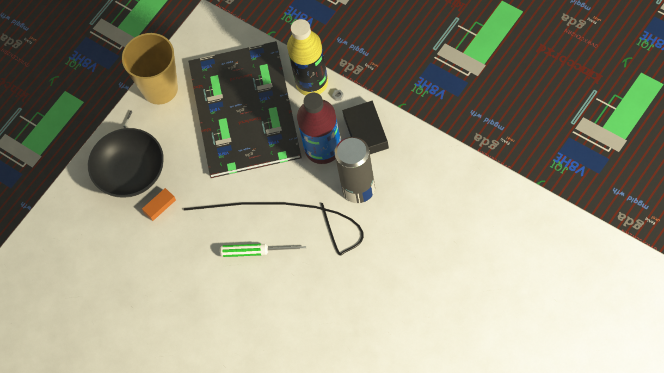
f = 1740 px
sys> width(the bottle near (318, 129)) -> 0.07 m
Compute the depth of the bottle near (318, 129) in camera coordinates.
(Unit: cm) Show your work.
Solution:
True span = 7.0 cm (from the question)
Endpoints: (300, 131), (337, 124)
Span in pixels = sqrt((337 - 300)^2 + (131 - 124)^2) = 38 px
Depth = focal length * true span / span in pixels = 1740 * 7.0 / 38 = 320.5 cm
